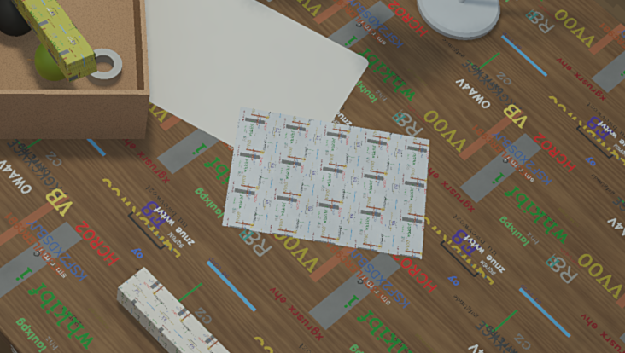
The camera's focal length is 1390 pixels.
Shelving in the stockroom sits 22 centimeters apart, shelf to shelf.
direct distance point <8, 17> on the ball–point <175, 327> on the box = 55 centimeters
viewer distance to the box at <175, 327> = 189 centimeters
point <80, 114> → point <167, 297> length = 30 centimeters
